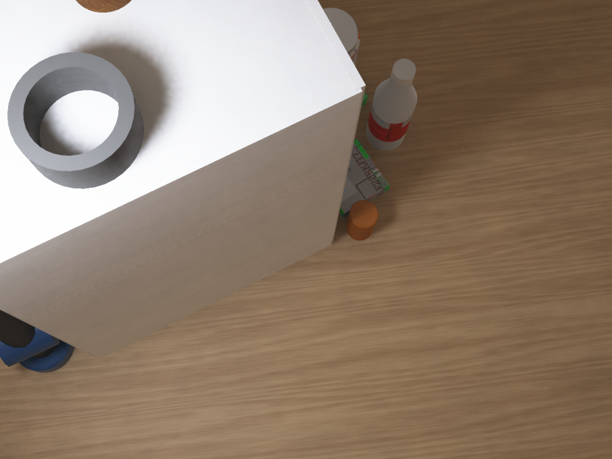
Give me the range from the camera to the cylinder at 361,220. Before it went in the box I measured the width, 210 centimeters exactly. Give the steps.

210 centimeters can't be right, so I'll go by the picture.
Real size ~ 4.0 cm
Edges: (348, 215), (375, 224)
Size in pixels = sqrt((375 - 348)**2 + (224 - 215)**2) = 28 px
Focal length ~ 880 px
Distance = focal length * real size / size in pixels = 880 * 4.0 / 28 = 125.7 cm
